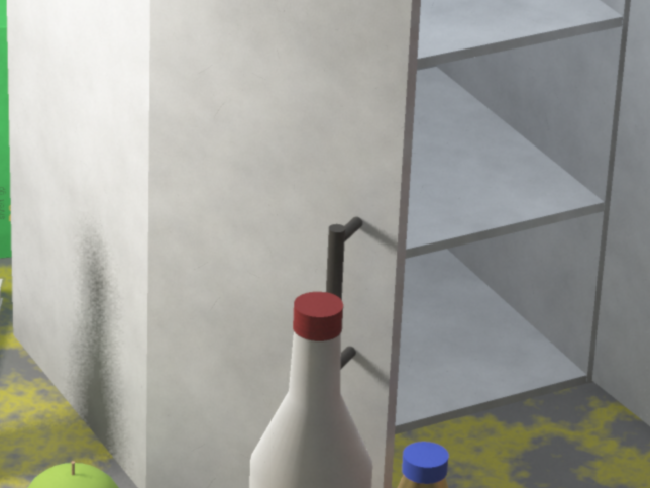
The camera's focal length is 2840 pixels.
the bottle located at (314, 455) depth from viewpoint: 1.73 m
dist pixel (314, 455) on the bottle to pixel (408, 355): 0.49 m
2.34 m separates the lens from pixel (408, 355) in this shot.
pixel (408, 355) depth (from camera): 2.34 m
